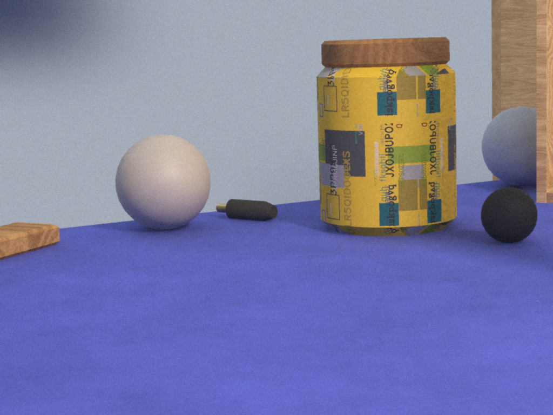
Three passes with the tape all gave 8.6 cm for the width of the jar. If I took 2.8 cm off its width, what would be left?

5.8 cm

